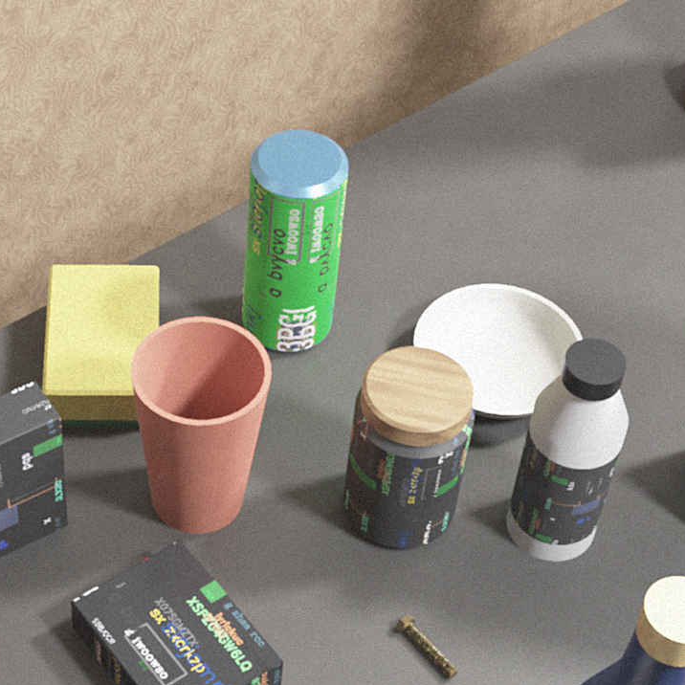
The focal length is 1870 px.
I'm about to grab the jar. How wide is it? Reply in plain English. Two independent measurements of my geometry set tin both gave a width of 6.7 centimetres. For the jar, the width is 6 centimetres.
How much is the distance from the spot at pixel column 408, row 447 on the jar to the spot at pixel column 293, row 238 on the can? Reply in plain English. The spot at pixel column 408, row 447 on the jar and the spot at pixel column 293, row 238 on the can are 14.6 centimetres apart.
